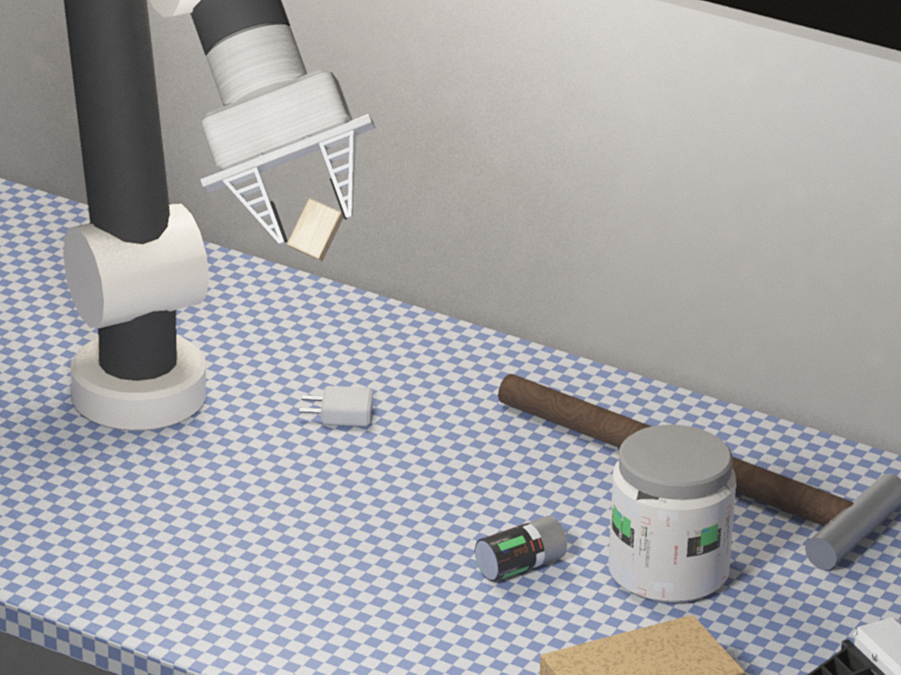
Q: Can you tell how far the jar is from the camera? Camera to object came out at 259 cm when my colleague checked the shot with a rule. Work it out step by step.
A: Distance from the camera: about 259.0 cm (your figure)
So the depth is 259.0 cm.
